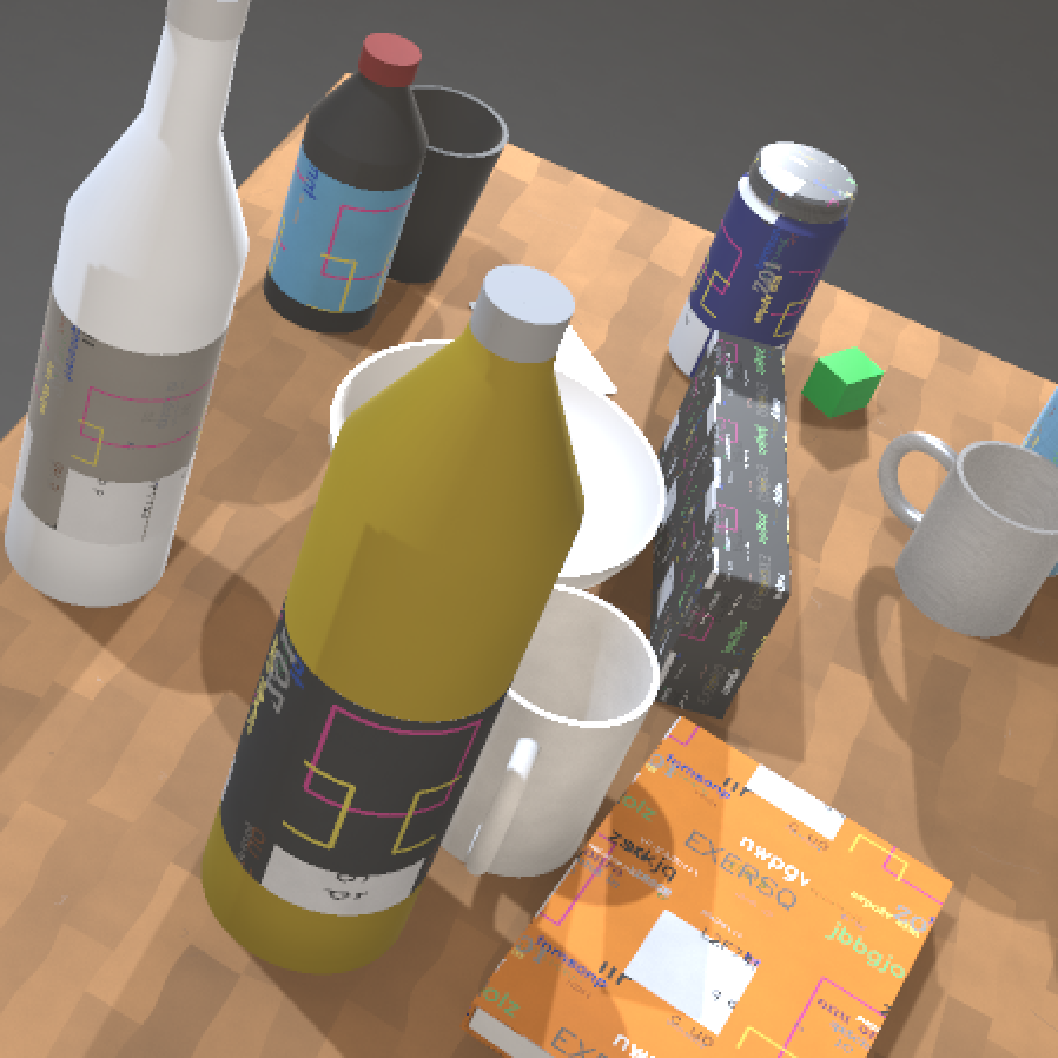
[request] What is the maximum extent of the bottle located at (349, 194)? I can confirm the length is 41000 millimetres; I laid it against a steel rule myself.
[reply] About 167 millimetres, going by the photo. Is 41000 millimetres a typo?
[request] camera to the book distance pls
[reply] roughly 875 millimetres
